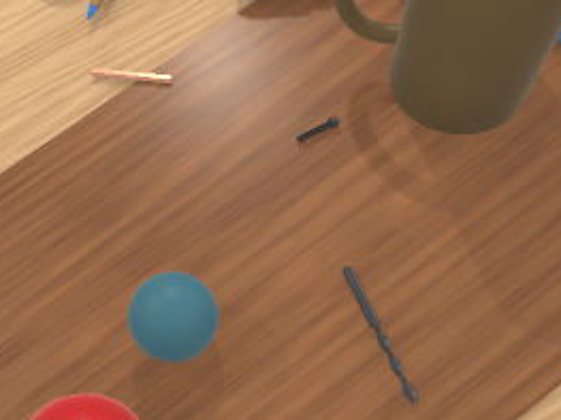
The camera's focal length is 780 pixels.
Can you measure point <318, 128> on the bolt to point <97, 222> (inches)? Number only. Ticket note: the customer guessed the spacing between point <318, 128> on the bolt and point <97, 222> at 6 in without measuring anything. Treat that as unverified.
5
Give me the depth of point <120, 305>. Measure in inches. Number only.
15.2
